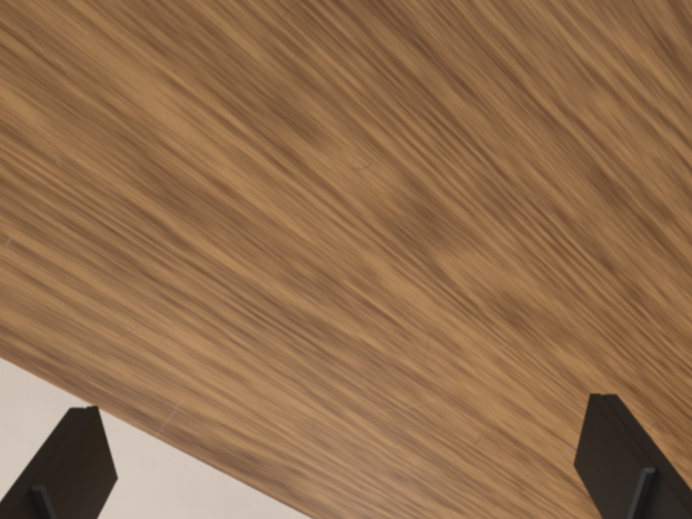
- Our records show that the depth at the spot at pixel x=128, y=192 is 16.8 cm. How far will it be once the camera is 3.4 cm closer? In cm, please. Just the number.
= 13.4
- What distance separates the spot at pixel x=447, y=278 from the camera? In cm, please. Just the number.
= 18.9
